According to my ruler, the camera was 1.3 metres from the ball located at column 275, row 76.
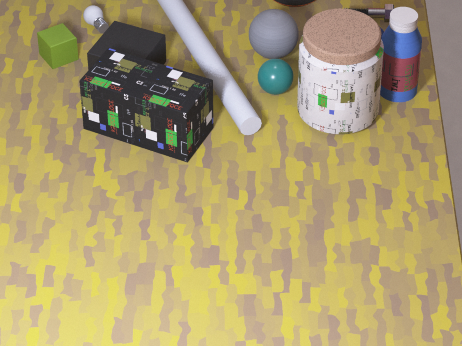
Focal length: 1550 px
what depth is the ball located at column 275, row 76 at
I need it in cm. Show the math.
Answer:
Distance = 130.0 cm (from the question)
No estimate is needed, so the answer is 130.0 cm.
